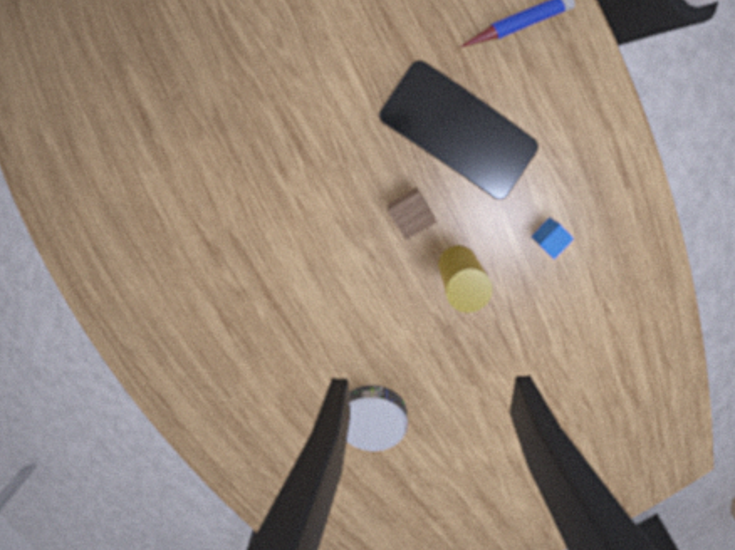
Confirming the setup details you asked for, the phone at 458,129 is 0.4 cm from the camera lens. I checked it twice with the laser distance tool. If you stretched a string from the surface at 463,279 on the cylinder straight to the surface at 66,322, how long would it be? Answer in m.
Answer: Roughly 1.953 m
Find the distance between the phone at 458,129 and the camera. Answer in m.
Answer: I think there's been a mix-up: it looks like 0.396 m, not 0.4 cm.
